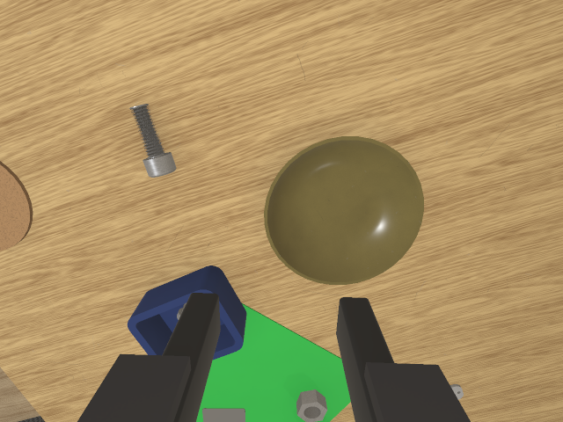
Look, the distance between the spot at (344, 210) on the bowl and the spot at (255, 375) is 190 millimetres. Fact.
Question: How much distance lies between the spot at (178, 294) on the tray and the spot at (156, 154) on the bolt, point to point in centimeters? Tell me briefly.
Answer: 10.7 centimeters

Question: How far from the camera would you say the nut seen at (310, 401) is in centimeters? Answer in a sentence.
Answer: The camera is 31.2 centimeters from the nut seen at (310, 401).

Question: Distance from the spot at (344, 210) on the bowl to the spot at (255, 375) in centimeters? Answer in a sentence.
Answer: I get 19 centimeters.

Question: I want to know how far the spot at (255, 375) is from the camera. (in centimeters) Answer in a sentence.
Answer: The camera is 31.5 centimeters from the spot at (255, 375).

